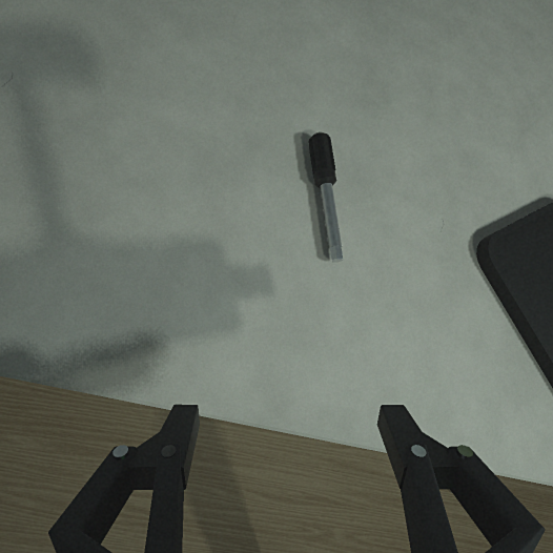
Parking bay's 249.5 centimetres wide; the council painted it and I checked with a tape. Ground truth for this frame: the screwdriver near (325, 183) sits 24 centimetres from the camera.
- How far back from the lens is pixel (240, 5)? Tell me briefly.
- The camera is 27.9 centimetres from pixel (240, 5).
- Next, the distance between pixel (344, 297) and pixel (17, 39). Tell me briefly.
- 25.8 centimetres
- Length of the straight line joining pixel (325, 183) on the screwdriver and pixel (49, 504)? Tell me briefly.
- It comes to 79 centimetres.
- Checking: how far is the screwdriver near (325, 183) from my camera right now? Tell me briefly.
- The stated value is 24 centimetres.
